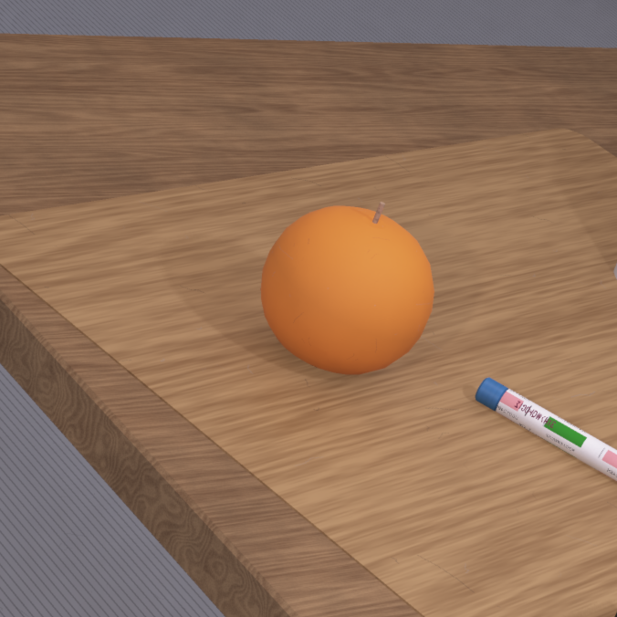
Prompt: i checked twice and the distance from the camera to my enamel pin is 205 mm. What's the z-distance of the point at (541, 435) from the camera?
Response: Approximately 1242 mm

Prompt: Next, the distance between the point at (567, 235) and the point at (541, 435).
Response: Approximately 245 mm

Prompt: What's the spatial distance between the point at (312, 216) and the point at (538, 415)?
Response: Approximately 143 mm

